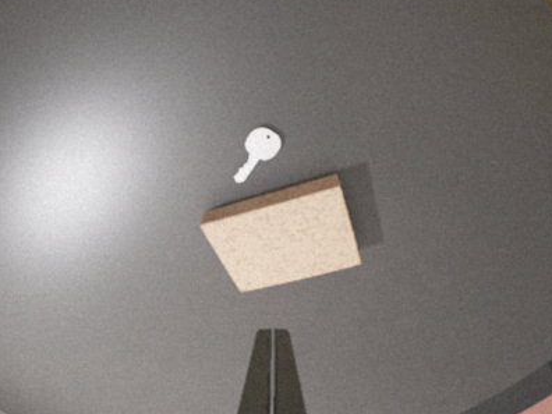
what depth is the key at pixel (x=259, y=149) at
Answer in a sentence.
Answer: The camera sees the key at pixel (x=259, y=149) at a depth of 284 mm.
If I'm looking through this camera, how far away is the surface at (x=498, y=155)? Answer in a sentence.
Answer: The z-distance from the camera to the surface at (x=498, y=155) is 284 mm.
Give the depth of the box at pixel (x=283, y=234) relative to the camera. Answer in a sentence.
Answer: The z-distance from the camera to the box at pixel (x=283, y=234) is 313 mm.
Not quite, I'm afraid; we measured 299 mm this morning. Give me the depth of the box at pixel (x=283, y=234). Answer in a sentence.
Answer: Relative to the camera, the box at pixel (x=283, y=234) sits at a depth of 299 mm.
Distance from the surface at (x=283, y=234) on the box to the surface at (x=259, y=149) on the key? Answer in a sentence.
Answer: As the crow flies, the surface at (x=259, y=149) on the key to the surface at (x=283, y=234) on the box is 77 mm.
